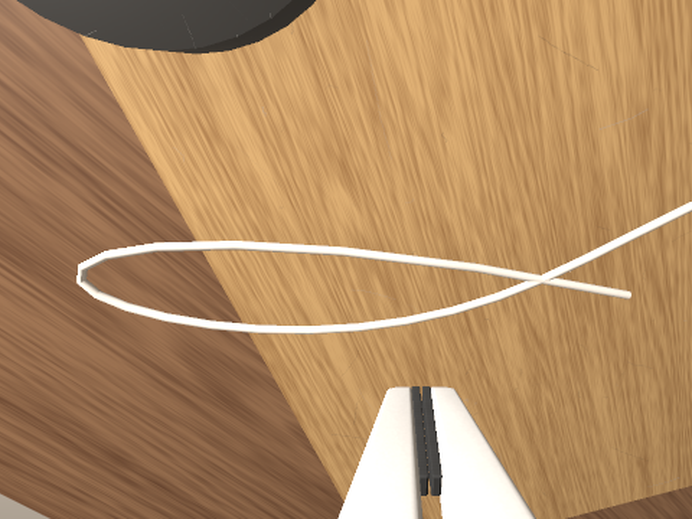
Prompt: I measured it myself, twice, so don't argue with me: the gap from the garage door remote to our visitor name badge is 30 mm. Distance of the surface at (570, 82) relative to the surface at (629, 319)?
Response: around 102 mm

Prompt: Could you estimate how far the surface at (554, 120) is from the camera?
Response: around 143 mm

